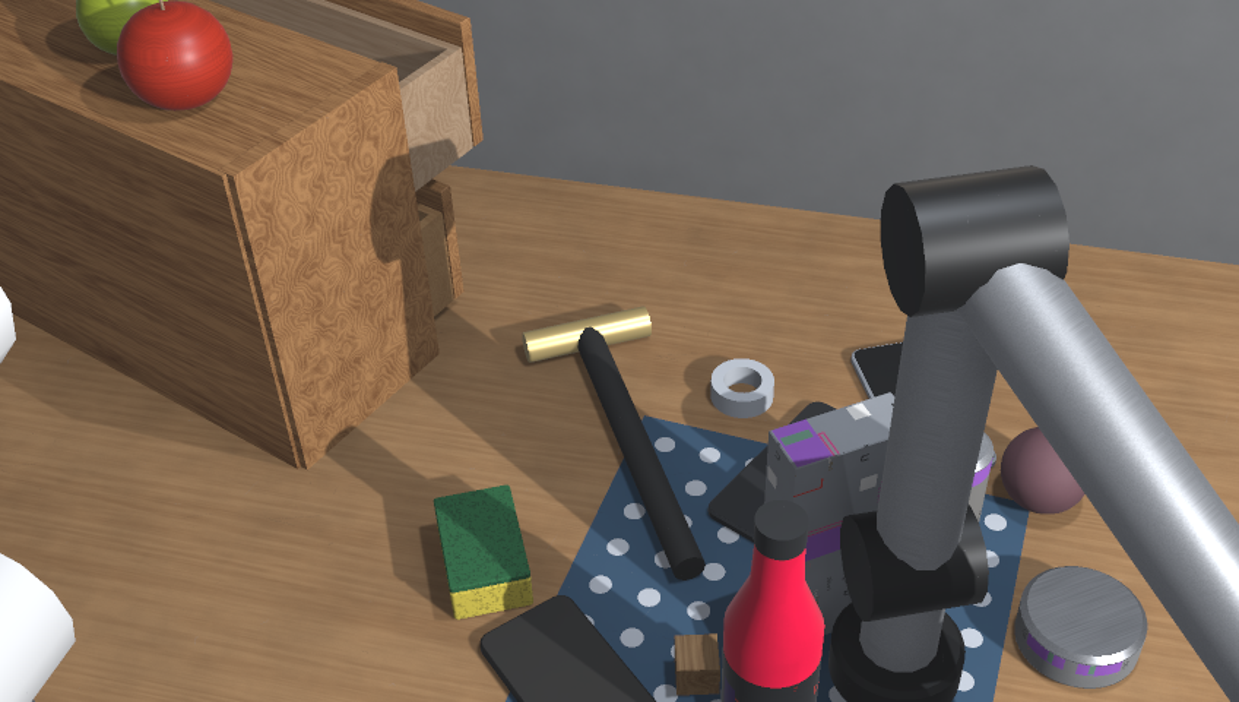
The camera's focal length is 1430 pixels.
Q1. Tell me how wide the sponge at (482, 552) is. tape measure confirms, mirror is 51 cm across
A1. 5.8 cm.

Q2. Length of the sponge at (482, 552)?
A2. 9.4 cm.

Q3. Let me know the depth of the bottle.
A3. 82 cm.

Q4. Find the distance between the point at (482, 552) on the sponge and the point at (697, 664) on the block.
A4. 18 cm.

